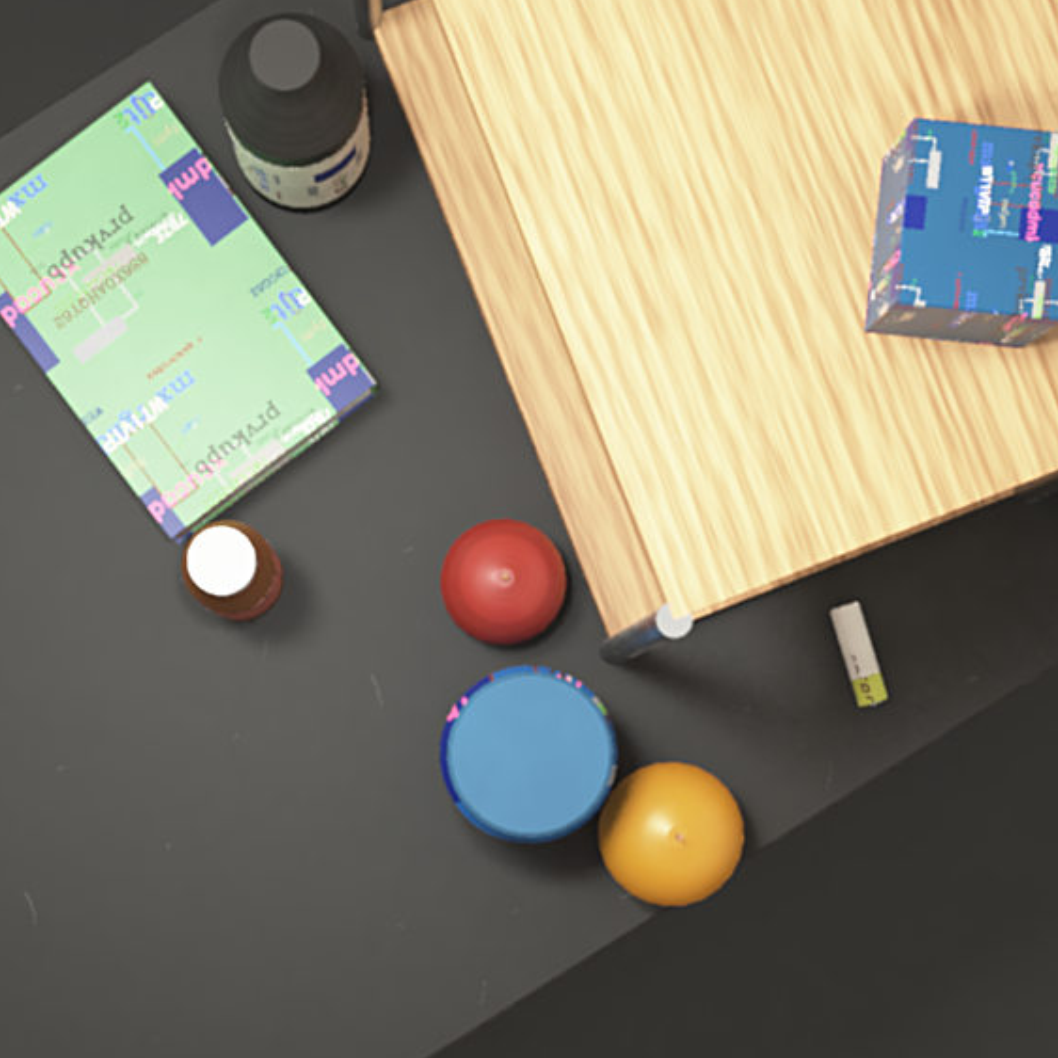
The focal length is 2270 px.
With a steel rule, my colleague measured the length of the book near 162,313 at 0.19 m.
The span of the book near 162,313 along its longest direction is 0.19 m.
